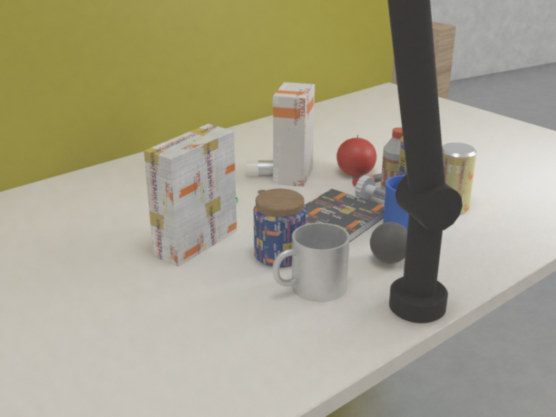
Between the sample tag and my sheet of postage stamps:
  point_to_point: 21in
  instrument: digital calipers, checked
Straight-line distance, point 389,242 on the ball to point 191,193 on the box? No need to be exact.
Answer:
roughly 13in
